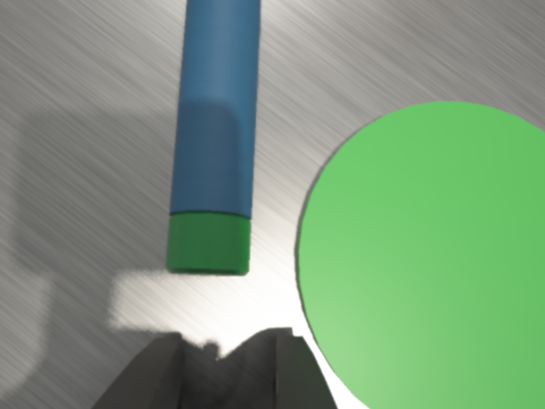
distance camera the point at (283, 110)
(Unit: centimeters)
Around 11.8 cm.
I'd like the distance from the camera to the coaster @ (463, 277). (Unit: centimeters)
Around 11 cm.
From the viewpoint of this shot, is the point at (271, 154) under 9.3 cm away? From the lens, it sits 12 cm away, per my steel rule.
No.
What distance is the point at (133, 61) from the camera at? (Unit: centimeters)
Around 12.1 cm.
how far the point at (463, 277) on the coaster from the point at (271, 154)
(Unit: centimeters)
Around 5.9 cm.
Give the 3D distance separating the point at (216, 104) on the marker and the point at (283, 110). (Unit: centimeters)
Around 2.7 cm.
